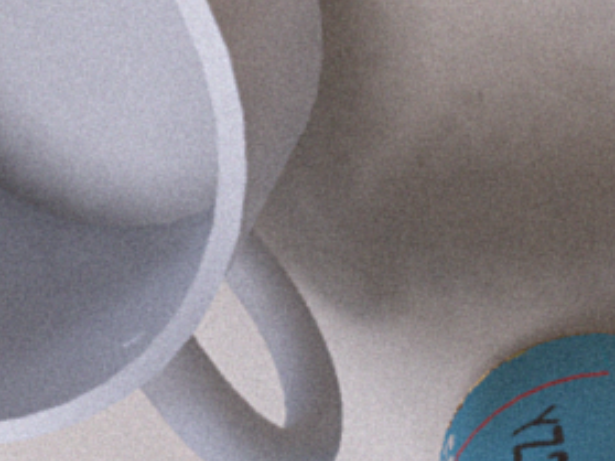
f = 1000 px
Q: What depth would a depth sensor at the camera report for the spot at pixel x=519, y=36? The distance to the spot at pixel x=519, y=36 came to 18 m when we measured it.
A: That 18 m doesn't fit this picture. I'd estimate 18.3cm.
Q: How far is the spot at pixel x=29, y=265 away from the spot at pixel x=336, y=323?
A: 6.1cm
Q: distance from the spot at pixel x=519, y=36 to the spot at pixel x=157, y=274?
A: 7.8cm
